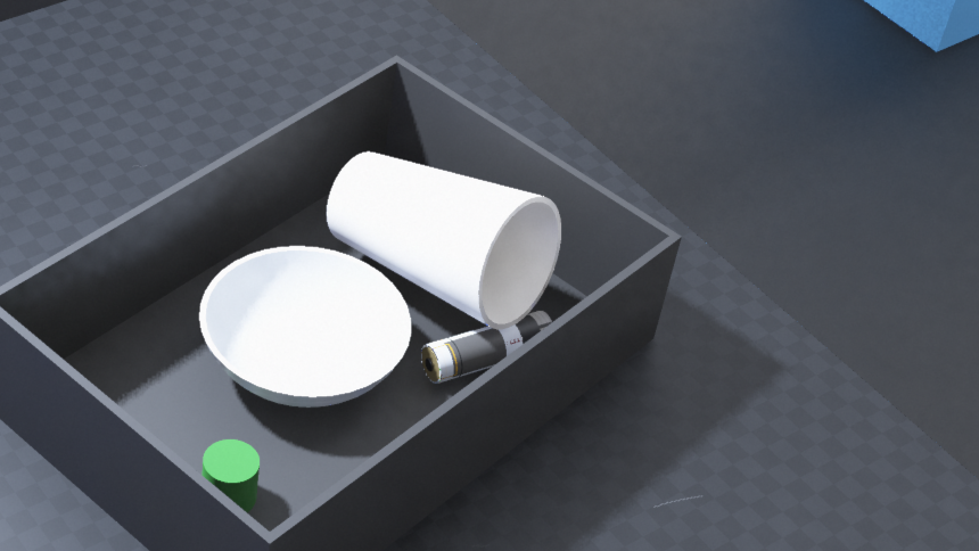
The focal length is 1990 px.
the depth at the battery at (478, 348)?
40.6 in.

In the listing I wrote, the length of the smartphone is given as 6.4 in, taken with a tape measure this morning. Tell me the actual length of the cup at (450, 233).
It's about 4.9 in long.

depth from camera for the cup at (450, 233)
Estimated at 39.9 in.

